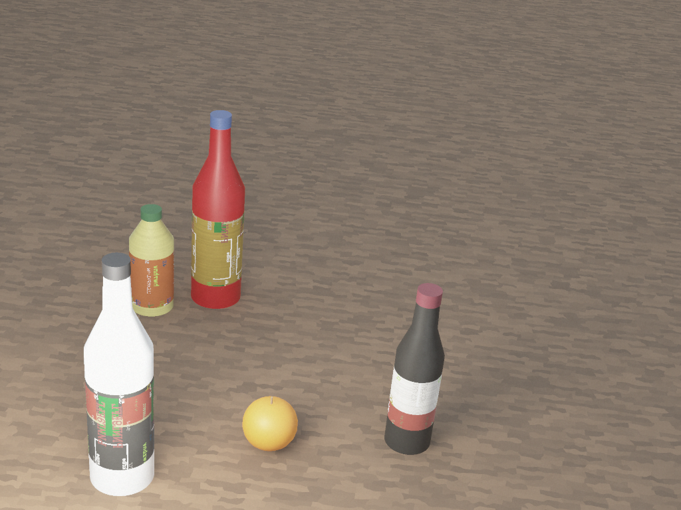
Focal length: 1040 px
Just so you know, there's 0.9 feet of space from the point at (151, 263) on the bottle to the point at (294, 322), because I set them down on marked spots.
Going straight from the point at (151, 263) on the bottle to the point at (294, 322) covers 0.9 feet.
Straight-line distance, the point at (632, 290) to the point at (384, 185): 2 feet.
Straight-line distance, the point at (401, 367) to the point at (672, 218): 3.6 feet.
